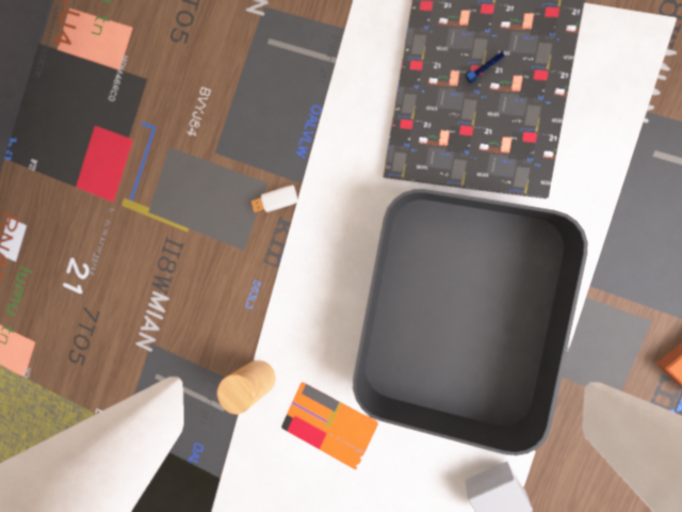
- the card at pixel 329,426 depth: 17 inches
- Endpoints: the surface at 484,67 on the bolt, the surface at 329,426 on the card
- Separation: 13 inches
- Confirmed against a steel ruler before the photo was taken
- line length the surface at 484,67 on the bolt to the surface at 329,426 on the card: 13 inches
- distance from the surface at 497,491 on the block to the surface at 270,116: 14 inches
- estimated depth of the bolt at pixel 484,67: 14 inches
